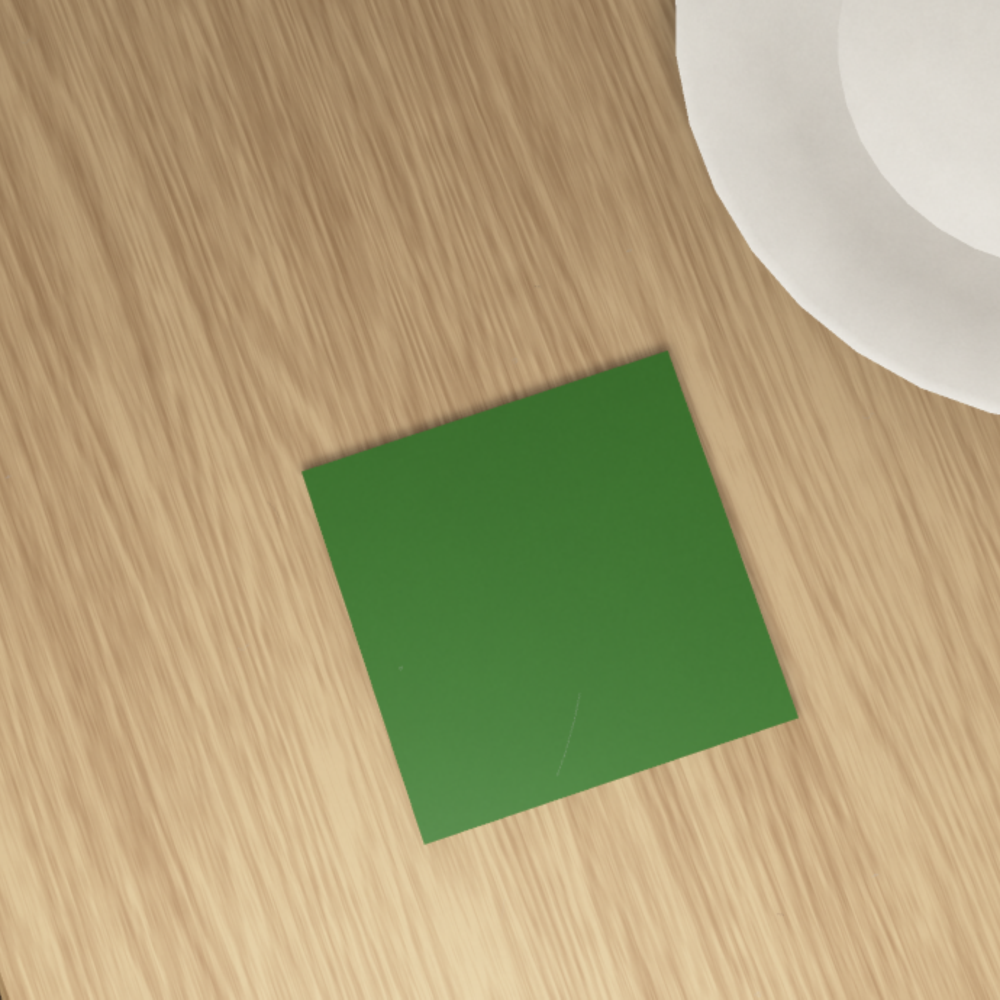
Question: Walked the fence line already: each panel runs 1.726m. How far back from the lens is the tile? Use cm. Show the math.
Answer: True span ≈ 9.4 cm
Opposite edges: (362, 658), (732, 535)
Span in the image = sqrt((732 - 362)^2 + (658 - 535)^2) = 390 px
Focal length ≈ 2390 px
Distance = focal length * true span / span in the image = 2390 * 9.4 / 390 = 57.6 cm
